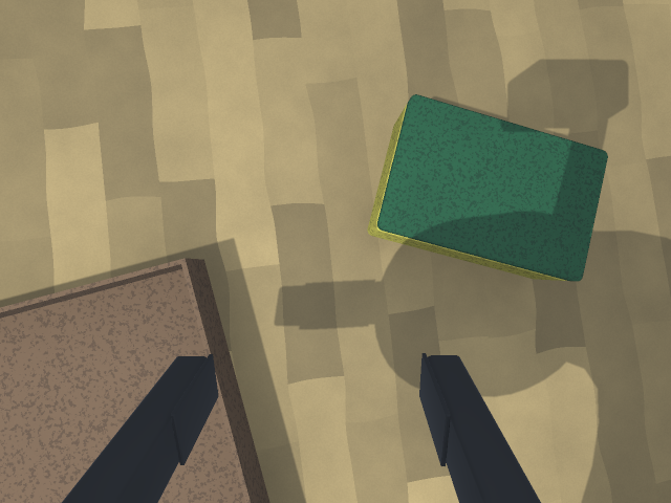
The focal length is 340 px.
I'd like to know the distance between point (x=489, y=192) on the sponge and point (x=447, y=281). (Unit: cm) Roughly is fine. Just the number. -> 5
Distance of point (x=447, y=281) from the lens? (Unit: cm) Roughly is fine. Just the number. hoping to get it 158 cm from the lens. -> 19
